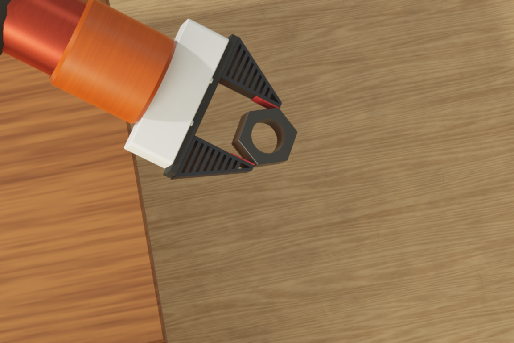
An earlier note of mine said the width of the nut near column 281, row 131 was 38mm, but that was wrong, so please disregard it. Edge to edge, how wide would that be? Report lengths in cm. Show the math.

Distance from the camera ≈ 99.1 cm
Opposite edges: (237, 127), (292, 146)
Size in pixels = sqrt((292 - 237)^2 + (146 - 127)^2) = 58 px
Focal length ≈ 1390 px
True size = distance from the camera * size in pixels / focal length = 99.1 * 58 / 1390 = 4.1 cm
